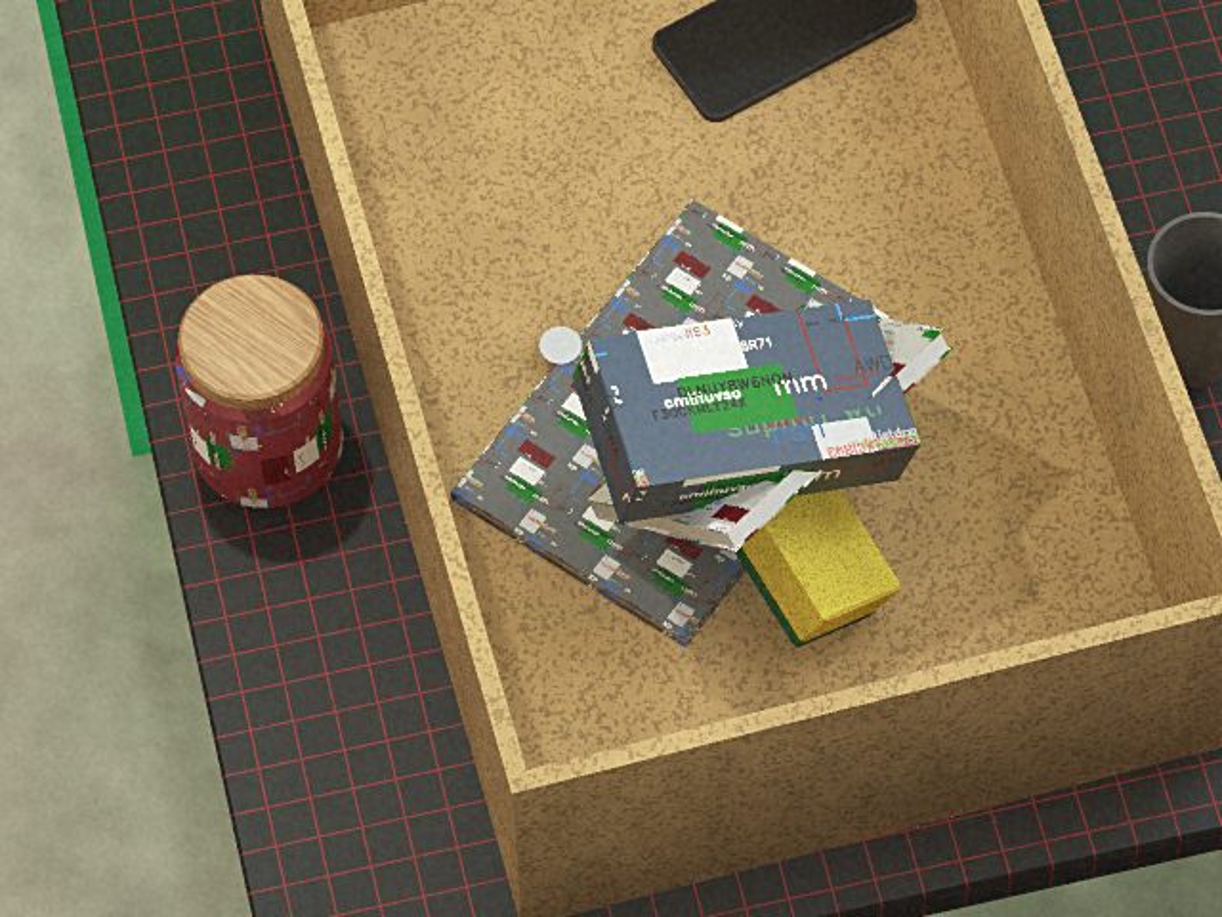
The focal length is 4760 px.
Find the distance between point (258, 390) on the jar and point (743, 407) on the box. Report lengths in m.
0.26

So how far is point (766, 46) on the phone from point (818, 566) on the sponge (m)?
0.37

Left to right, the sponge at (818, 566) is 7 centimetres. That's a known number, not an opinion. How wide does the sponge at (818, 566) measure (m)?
0.07

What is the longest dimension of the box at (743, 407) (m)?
0.17

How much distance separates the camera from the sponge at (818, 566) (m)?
2.65

